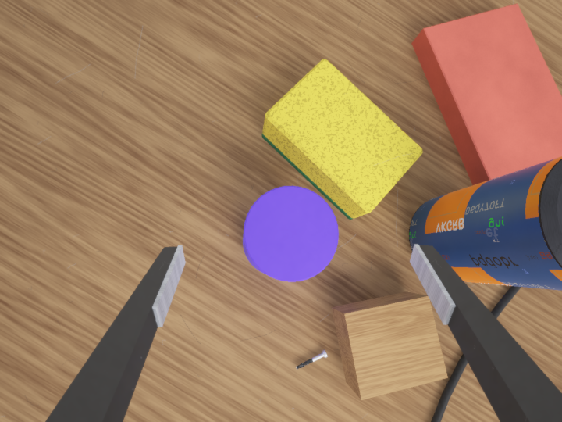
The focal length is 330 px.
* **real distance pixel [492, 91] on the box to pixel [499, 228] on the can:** 0.16 m
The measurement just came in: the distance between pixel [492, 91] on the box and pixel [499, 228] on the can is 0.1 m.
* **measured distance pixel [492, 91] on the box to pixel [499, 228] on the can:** 0.1 m
